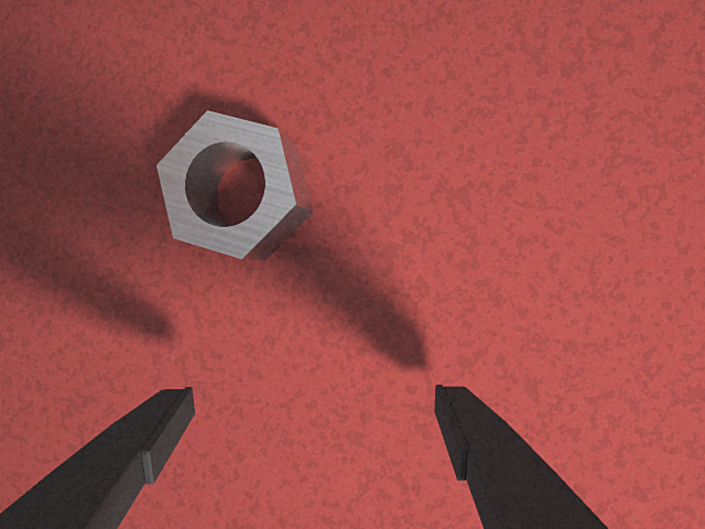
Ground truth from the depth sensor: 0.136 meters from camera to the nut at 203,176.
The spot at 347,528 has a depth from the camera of 0.141 meters.
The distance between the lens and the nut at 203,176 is 0.136 meters.
